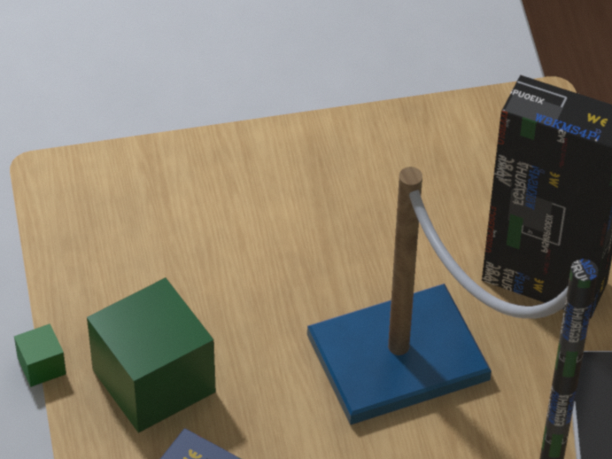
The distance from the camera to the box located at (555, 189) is 150 cm.
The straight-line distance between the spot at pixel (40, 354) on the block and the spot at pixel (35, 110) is 24 cm.
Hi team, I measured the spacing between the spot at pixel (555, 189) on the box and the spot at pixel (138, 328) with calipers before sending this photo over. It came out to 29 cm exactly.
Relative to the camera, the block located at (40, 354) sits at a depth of 155 cm.
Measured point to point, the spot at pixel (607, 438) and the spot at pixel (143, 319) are 32 cm apart.
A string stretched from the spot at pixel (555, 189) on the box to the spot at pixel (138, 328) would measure 29 cm.
